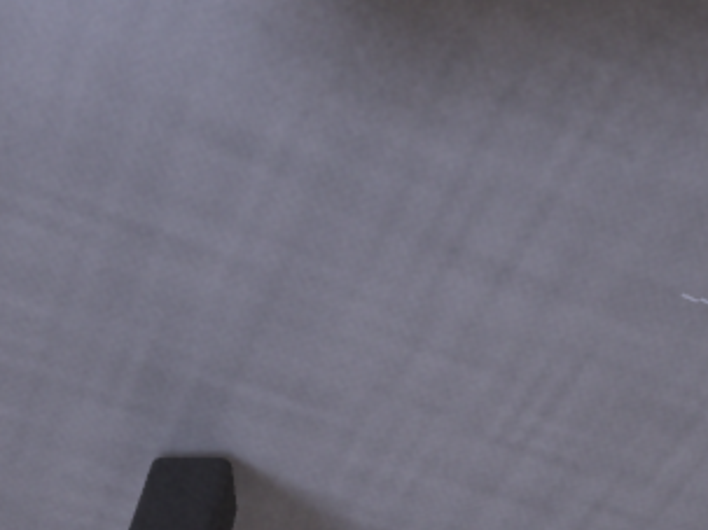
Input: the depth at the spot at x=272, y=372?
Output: 3.7 in
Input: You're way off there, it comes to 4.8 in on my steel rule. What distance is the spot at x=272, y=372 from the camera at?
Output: 4.8 in
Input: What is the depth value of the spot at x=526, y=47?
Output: 3.8 in
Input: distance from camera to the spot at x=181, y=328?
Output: 4.6 in
